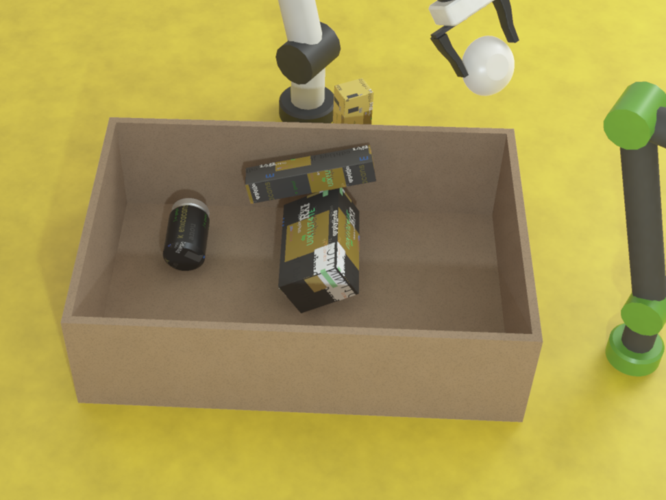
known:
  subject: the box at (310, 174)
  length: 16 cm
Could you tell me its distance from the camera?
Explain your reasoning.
Actual size = 16.0 cm (your figure)
Edges: (245, 186), (373, 163)
Size in the image = √((373 - 245)² + (186 - 163)²) = 130 px
Focal length ≈ 1160 px
Distance = focal length · actual size / size in the image = 1160 · 16.0 / 130 = 142.8 cm
